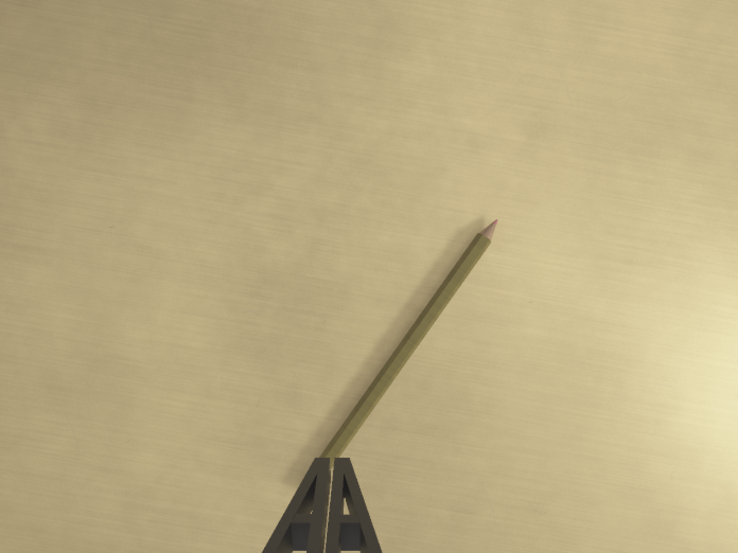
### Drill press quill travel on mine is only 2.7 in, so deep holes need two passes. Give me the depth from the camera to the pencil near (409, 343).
10.3 in

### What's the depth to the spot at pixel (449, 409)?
10.6 in

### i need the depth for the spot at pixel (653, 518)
10.7 in

